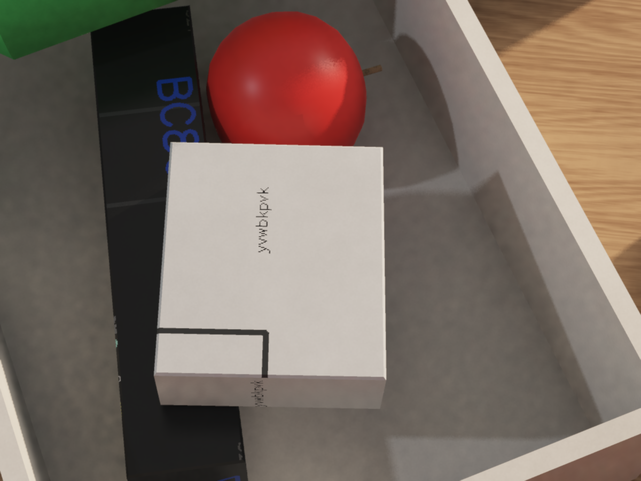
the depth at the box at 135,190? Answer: 45.7 centimetres
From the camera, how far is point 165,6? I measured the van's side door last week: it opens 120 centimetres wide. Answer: 54.3 centimetres
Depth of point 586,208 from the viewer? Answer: 50.9 centimetres
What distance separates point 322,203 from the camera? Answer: 42.4 centimetres
